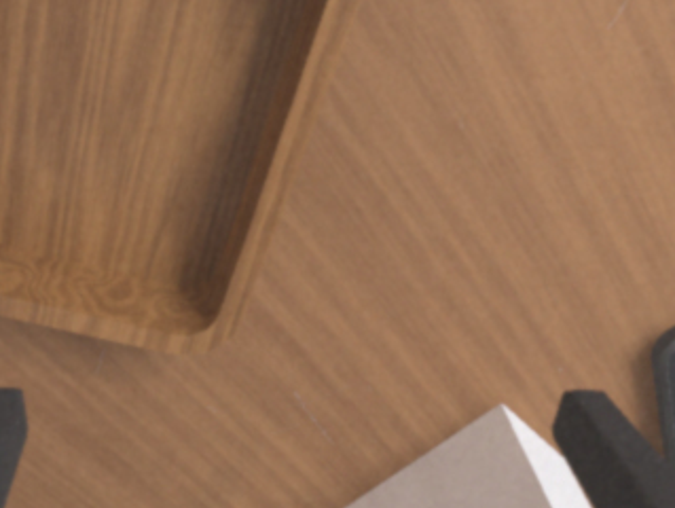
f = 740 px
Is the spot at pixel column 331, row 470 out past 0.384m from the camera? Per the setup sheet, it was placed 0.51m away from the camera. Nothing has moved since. Yes.
